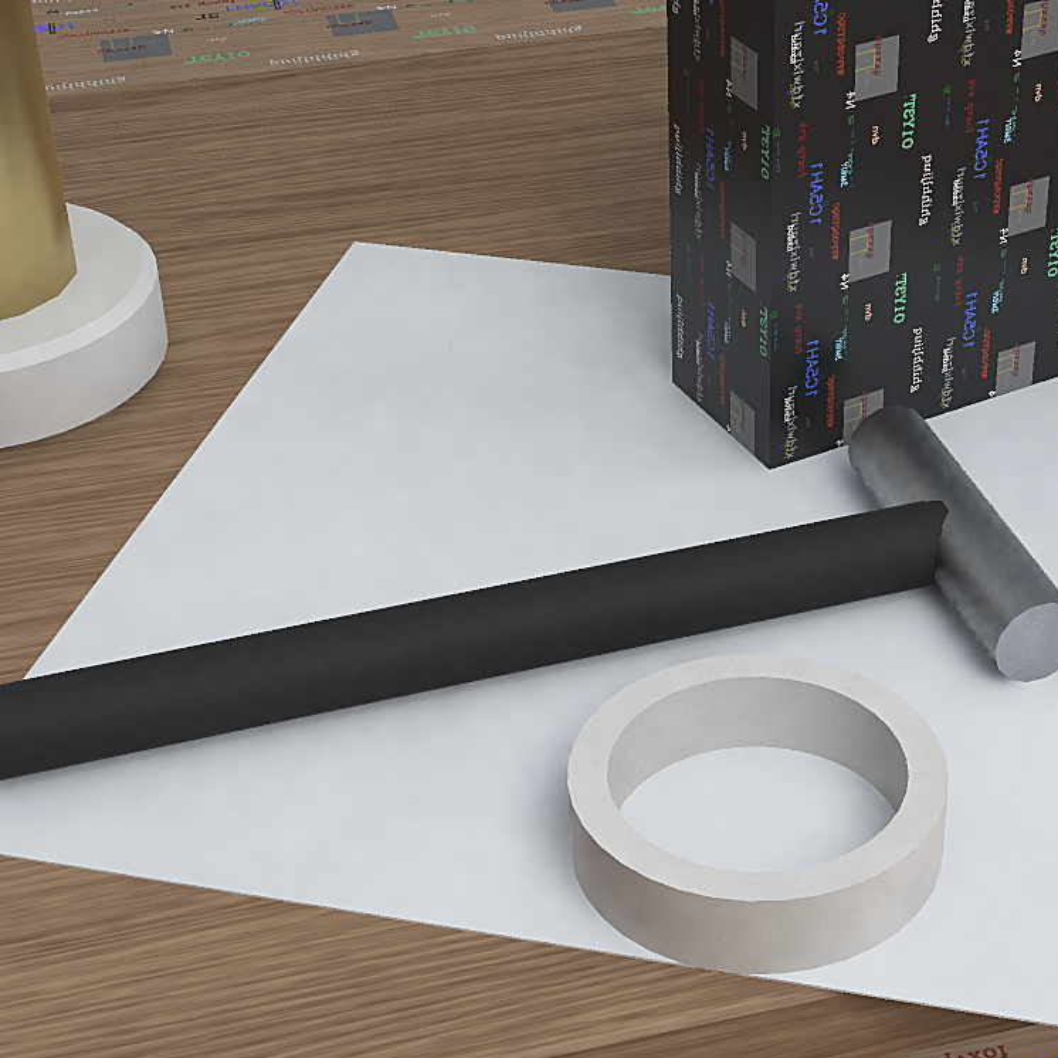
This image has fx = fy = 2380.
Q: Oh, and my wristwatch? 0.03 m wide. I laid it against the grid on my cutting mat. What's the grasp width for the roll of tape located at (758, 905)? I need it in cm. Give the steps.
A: Depth ≈ 58.6 cm
Endpoints: (569, 814), (945, 814)
Size in pixels = 945 - 569 = 376 px
Real size = depth × size in pixels / focal length = 58.6 × 376 / 2380 = 9.3 cm
